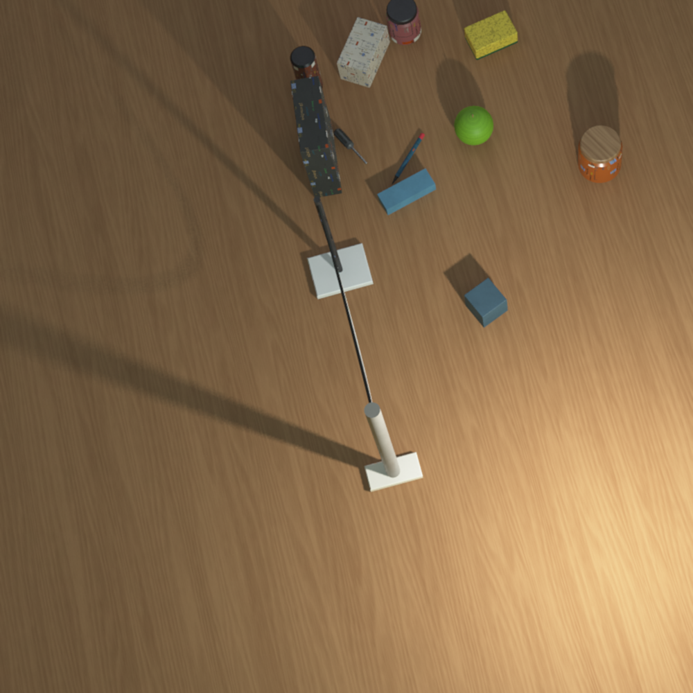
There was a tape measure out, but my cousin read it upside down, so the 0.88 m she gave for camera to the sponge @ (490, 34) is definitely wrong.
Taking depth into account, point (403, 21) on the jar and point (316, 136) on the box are 0.38 m apart.
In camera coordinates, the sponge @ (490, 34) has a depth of 3.63 m.
